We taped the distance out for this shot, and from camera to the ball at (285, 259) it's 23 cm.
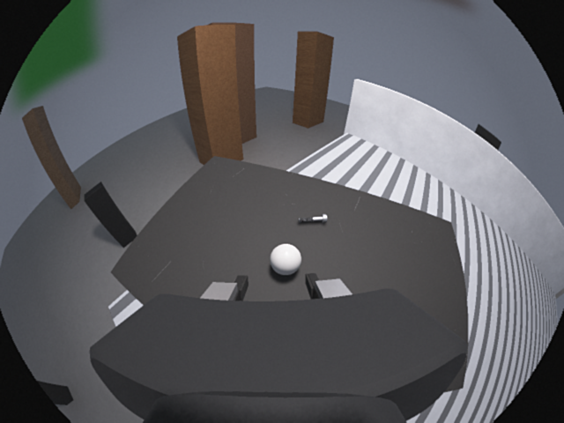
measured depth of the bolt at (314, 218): 31.6 cm
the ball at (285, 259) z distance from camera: 23 cm
